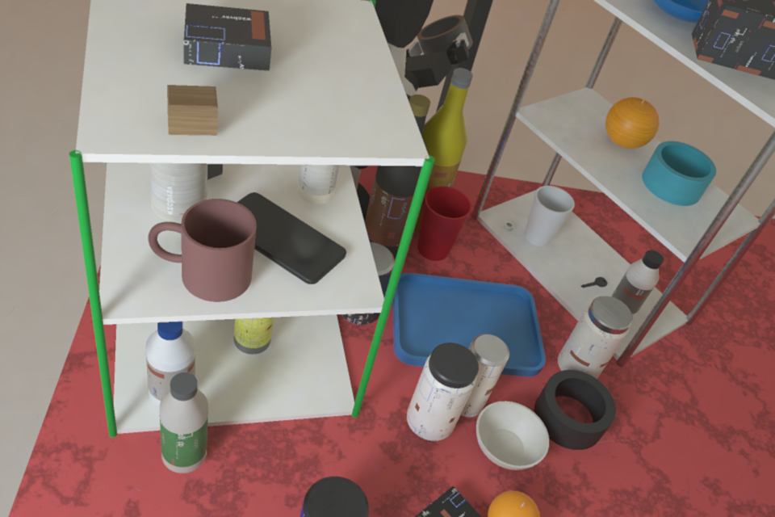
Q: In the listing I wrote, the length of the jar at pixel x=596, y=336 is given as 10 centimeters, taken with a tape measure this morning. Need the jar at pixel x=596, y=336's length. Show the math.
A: True size ≈ 10.0 cm (your figure)
Answer: 10.0 cm
